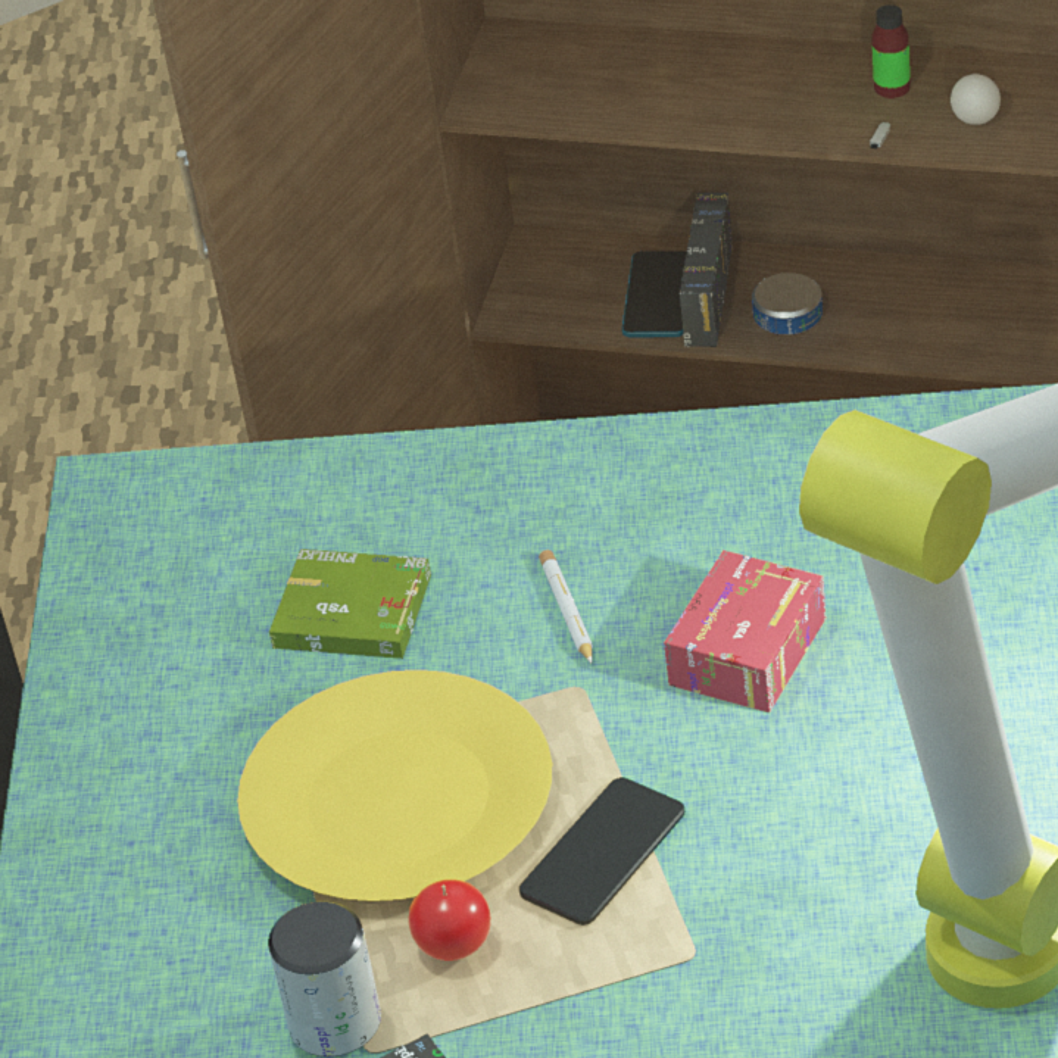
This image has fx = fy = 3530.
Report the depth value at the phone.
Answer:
9.6 feet
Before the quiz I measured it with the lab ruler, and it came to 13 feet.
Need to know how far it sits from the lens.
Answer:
13 feet
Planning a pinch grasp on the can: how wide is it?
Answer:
0.3 feet
